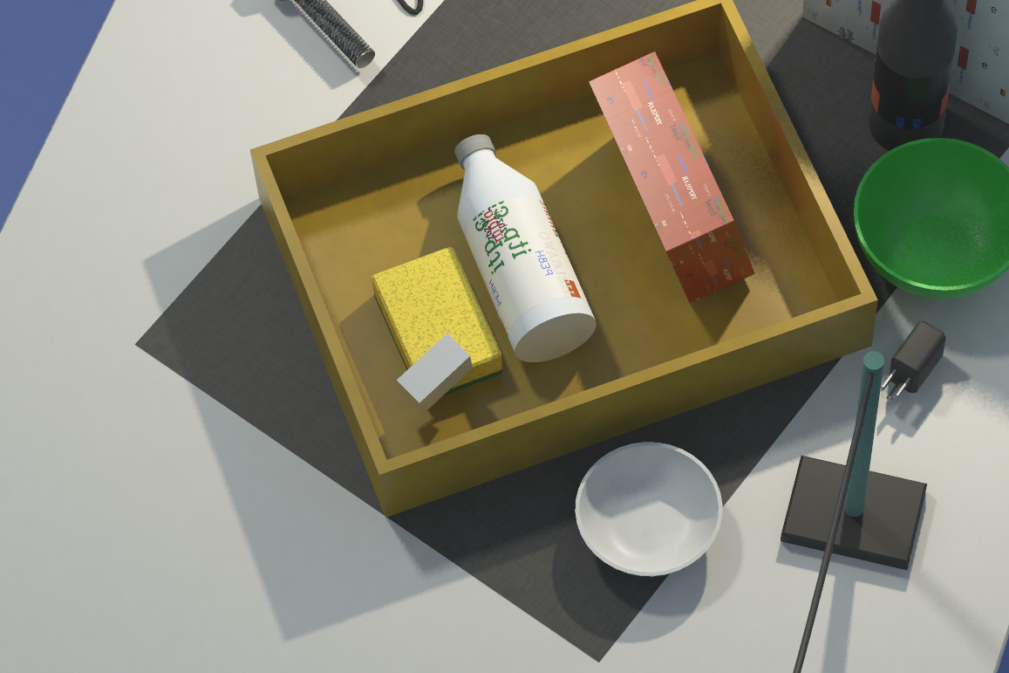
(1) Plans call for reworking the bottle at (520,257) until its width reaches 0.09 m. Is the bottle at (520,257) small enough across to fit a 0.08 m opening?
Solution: Yes.
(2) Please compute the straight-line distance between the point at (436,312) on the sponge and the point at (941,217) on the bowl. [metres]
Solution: 0.41 m.
